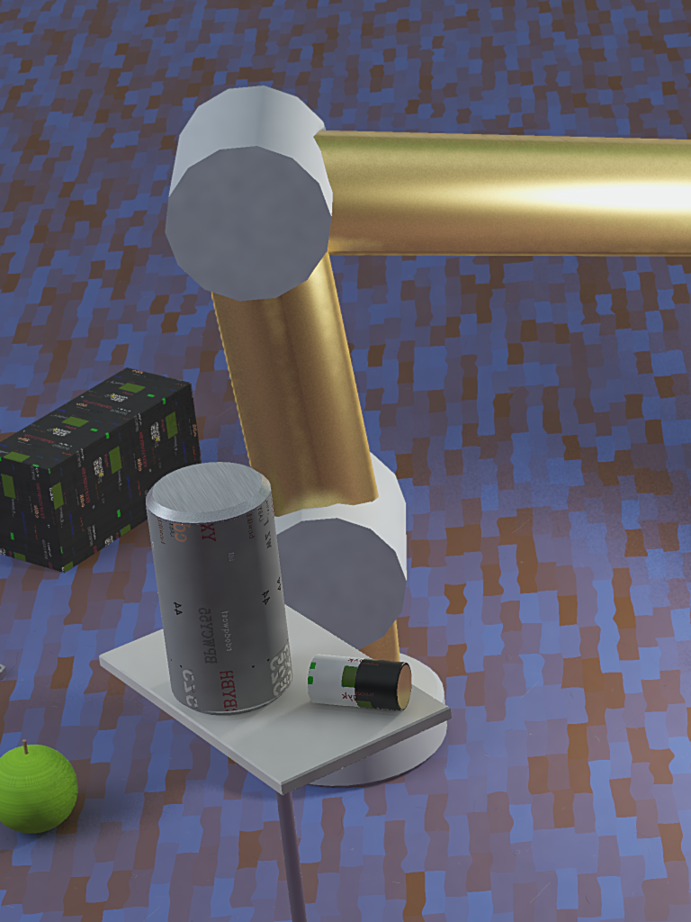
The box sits 2.36 meters from the camera.
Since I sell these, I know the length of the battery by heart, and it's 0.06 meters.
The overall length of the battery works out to 0.06 meters.
